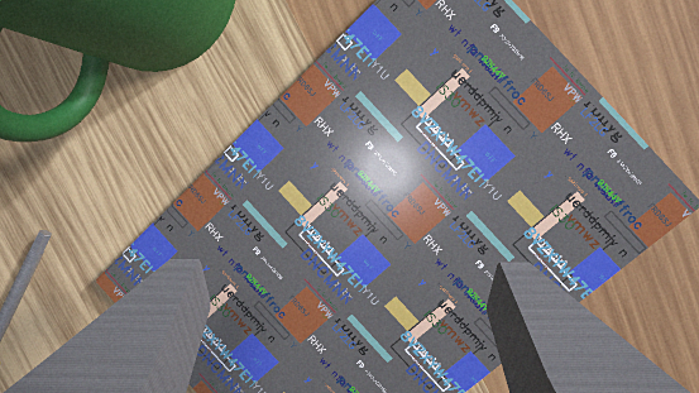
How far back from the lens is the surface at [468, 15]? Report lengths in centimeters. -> 18.4 cm
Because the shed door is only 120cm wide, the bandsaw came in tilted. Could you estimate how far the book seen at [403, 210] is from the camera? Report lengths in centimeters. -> 19.3 cm
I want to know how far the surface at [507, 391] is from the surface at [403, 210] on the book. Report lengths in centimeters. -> 9.5 cm
